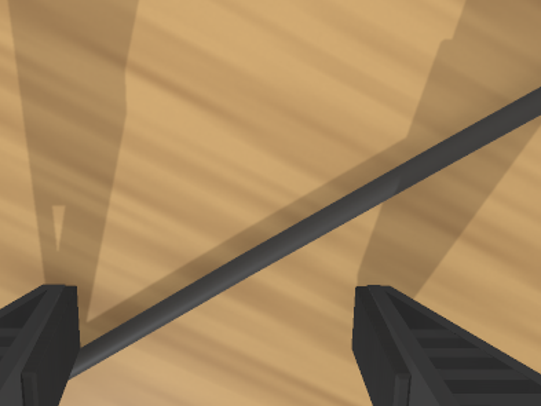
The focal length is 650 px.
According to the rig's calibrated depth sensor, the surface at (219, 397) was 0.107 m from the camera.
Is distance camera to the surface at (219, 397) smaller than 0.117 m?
yes
